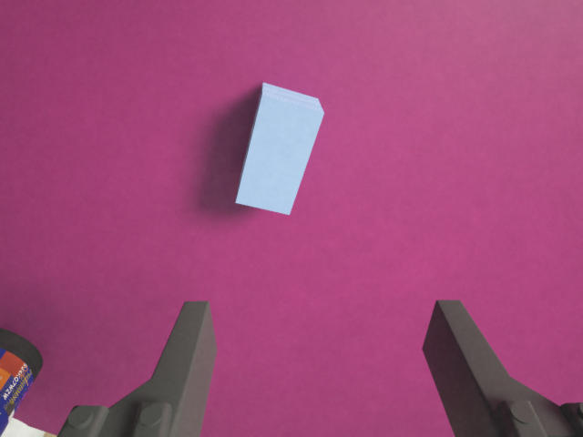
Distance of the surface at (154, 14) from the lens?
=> 17.2 centimeters
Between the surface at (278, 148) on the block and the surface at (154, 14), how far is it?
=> 8.6 centimeters
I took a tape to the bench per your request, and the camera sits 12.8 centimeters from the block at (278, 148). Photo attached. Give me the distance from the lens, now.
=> 12.8 centimeters
